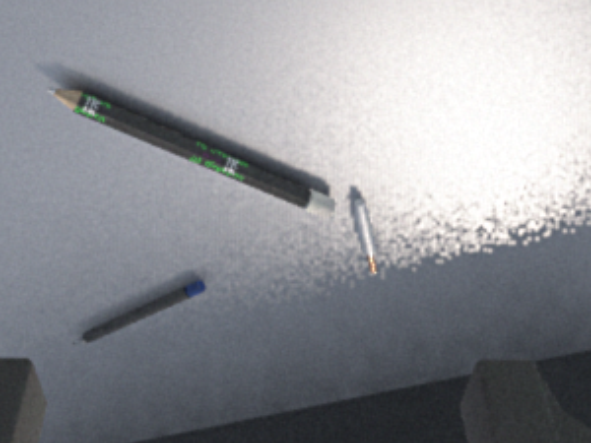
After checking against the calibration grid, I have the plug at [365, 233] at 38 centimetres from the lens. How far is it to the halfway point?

19 centimetres

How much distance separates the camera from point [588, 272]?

41.6 centimetres

